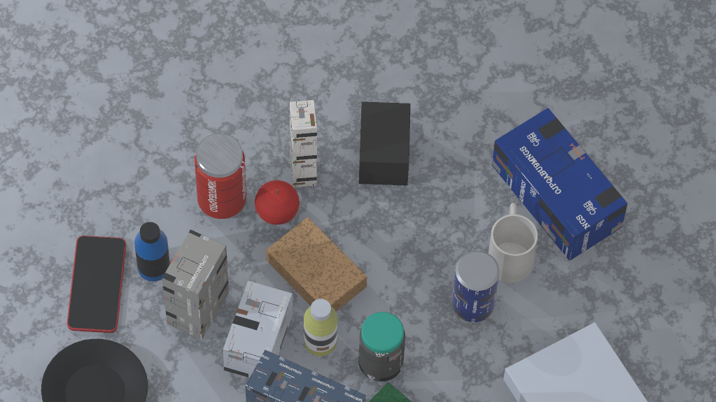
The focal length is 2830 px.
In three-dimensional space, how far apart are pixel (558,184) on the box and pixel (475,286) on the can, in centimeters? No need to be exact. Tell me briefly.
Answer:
The distance is about 24 centimetres.
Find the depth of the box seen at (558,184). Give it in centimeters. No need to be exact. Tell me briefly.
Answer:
The depth is 433 centimetres.
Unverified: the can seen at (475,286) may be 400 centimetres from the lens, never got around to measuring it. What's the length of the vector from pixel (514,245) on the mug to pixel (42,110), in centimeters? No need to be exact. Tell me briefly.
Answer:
78 centimetres or so.
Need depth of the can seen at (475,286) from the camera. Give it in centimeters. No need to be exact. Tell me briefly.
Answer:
Around 421 centimetres.
